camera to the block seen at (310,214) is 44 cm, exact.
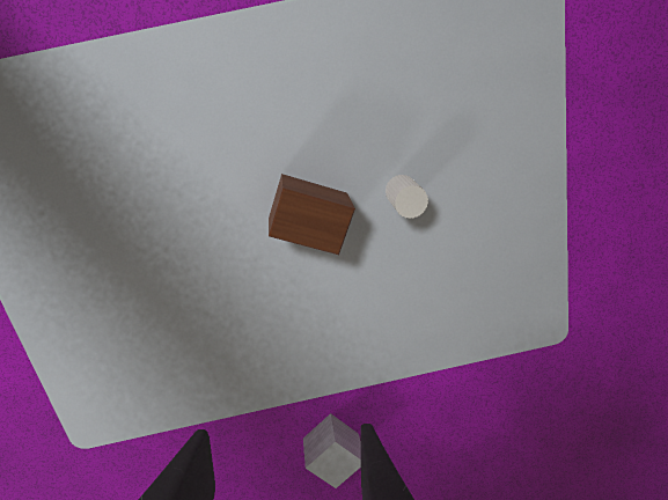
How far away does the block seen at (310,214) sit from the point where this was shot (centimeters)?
44 cm
